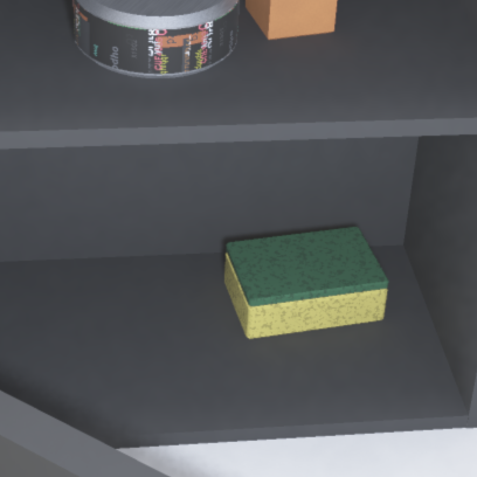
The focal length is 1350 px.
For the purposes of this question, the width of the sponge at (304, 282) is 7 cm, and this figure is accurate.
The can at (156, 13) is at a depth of 75 cm.
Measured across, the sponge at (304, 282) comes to 7 cm.
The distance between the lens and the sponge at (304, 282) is 92 cm.
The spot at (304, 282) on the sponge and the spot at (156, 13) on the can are 26 cm apart.
